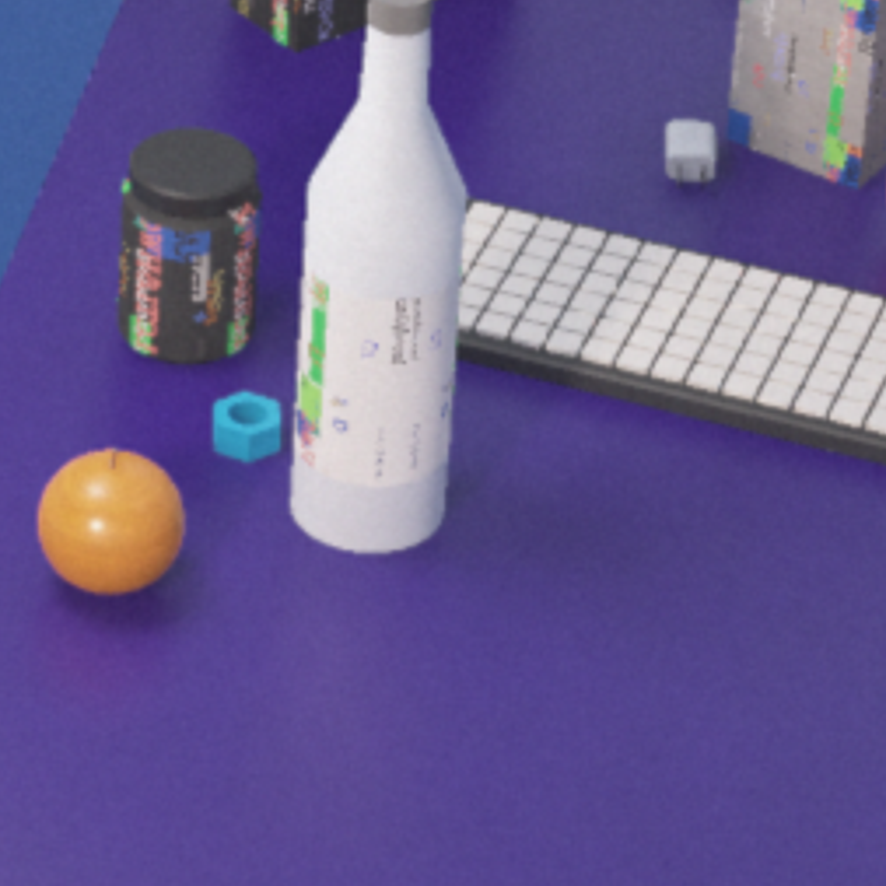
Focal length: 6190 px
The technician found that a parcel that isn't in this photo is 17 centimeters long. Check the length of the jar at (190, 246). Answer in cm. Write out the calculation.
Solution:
Depth: about 314.7 cm
Endpoints: (183, 363), (195, 132)
Apparent size = sqrt((195 - 183)^2 + (363 - 132)^2) = 231 px
Physical size = depth * apparent size / focal length = 314.7 * 231 / 6190 = 11.7 cm
